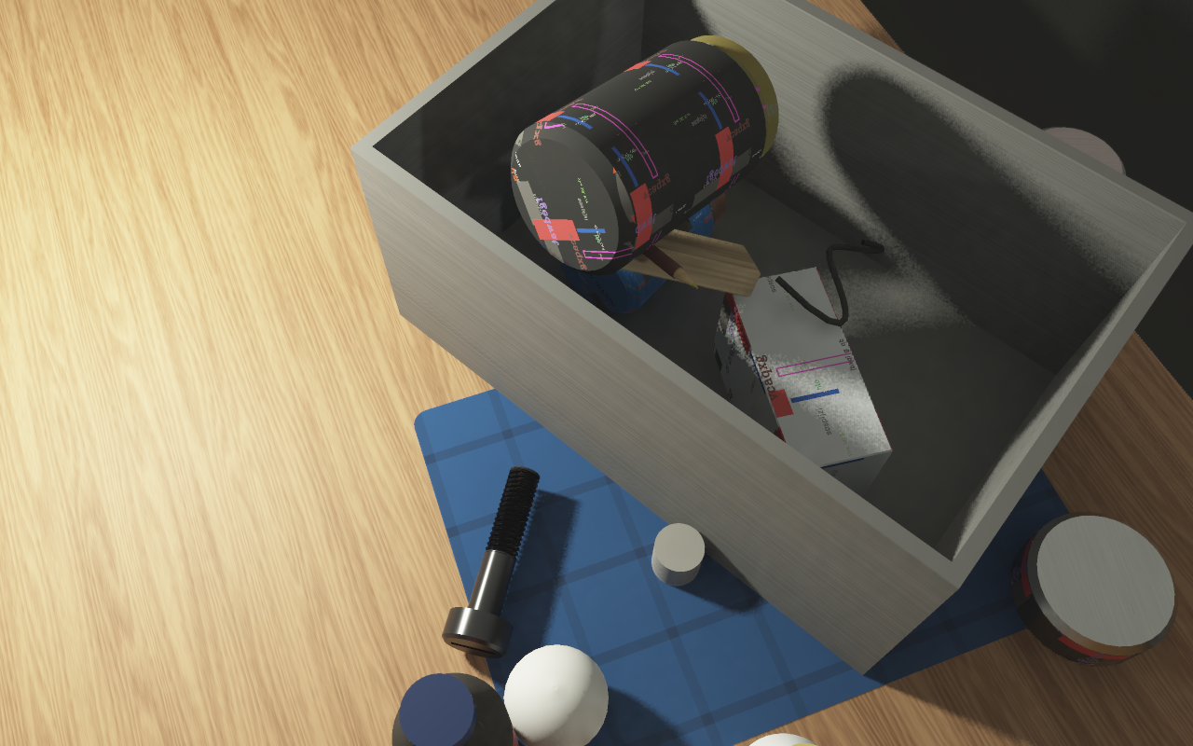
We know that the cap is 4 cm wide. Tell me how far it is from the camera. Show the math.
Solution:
Physical span: about 4.0 cm (your figure)
Endpoints: (653, 548), (701, 560)
Span in pixels = sqrt((701 - 653)^2 + (560 - 548)^2) = 49 px
Focal length: about 1000 px
Depth = focal length * physical span / span in pixels = 1000 * 4.0 / 49 = 81.6 cm
